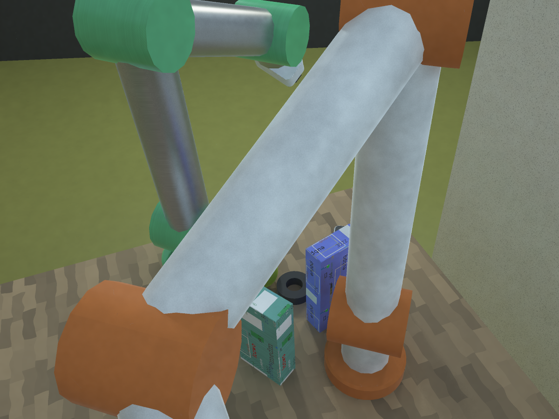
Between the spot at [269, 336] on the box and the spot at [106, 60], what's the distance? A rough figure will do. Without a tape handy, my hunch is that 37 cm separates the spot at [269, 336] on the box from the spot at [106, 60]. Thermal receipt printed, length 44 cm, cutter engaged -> about 45 cm
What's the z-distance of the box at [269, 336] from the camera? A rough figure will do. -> about 76 cm
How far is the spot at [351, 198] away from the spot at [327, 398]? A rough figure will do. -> about 50 cm
